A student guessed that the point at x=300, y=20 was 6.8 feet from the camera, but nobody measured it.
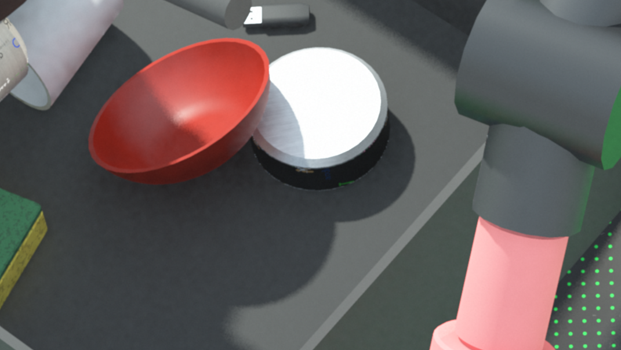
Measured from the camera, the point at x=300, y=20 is 6.2 feet away.
